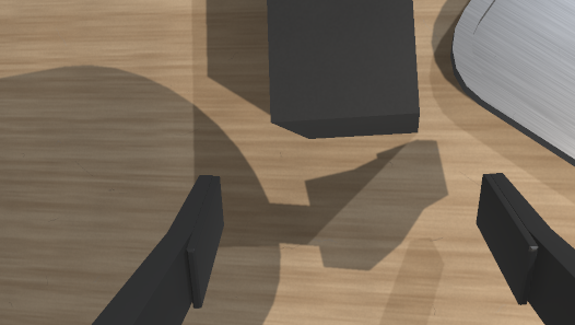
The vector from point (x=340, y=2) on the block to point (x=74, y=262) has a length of 5.9 inches.
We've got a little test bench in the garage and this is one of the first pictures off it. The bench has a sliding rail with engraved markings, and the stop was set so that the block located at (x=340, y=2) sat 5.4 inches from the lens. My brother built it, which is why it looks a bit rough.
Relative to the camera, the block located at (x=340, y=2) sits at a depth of 5.4 inches.
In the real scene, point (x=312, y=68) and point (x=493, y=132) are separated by 3 inches, point to point.
